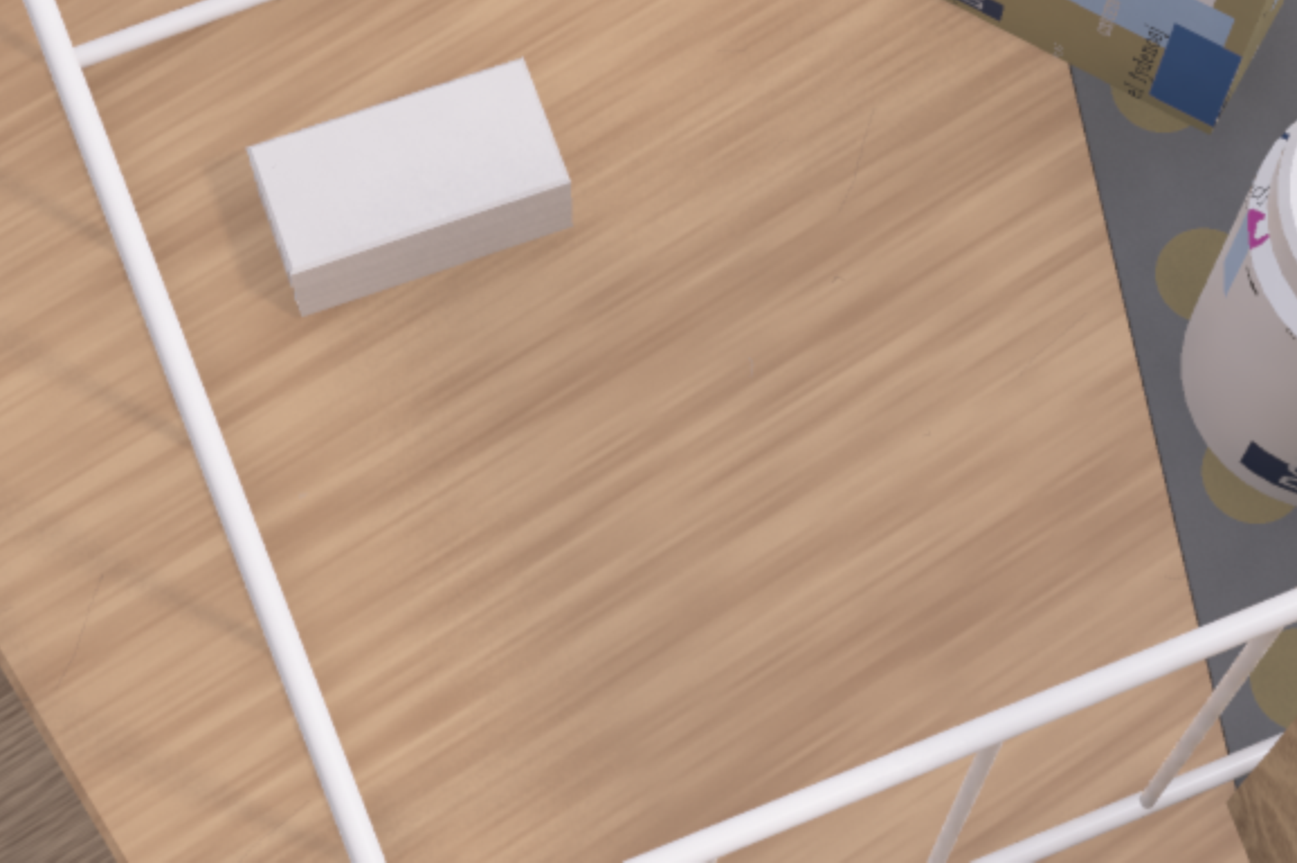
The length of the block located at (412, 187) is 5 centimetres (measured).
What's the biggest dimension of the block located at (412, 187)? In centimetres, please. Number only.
5
